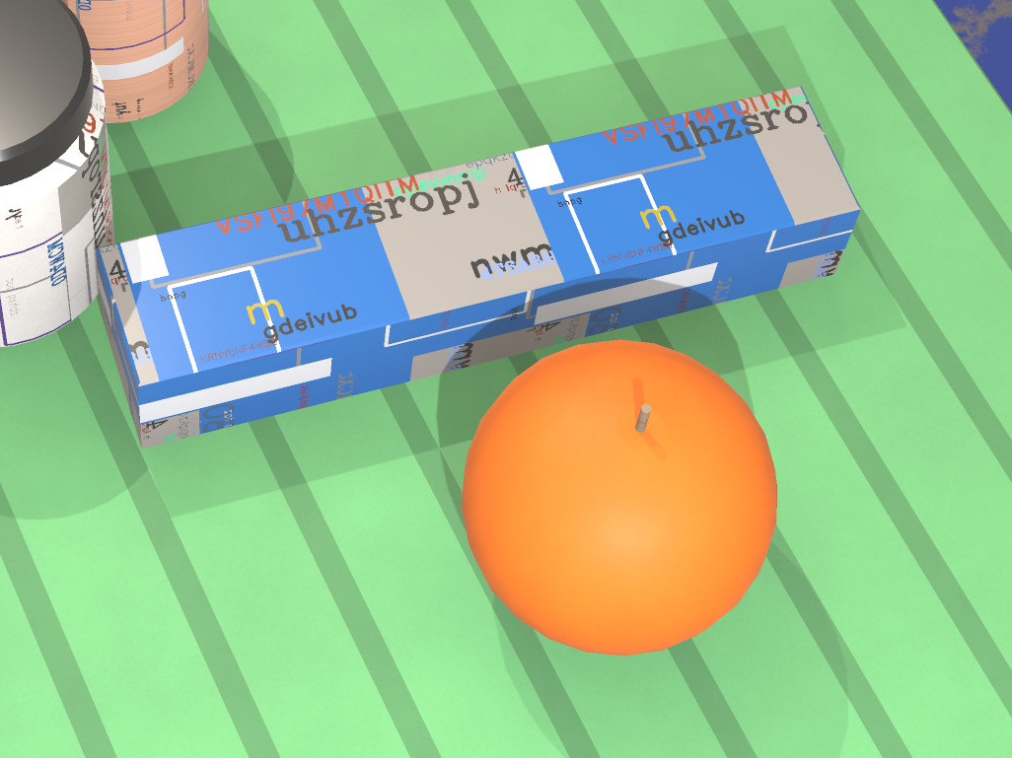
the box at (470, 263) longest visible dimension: 21.3 centimeters.
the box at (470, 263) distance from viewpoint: 67.9 centimeters.
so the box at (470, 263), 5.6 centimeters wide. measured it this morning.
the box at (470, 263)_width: 5.6 centimeters.
